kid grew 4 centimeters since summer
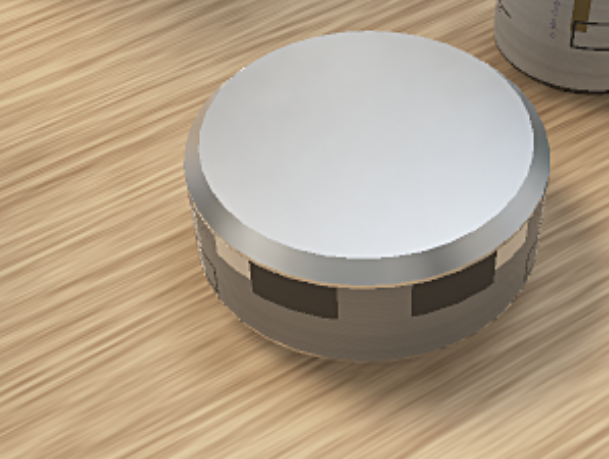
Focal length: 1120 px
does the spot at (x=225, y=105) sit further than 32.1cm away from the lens no
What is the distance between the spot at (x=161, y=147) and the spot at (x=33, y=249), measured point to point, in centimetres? 4.8cm
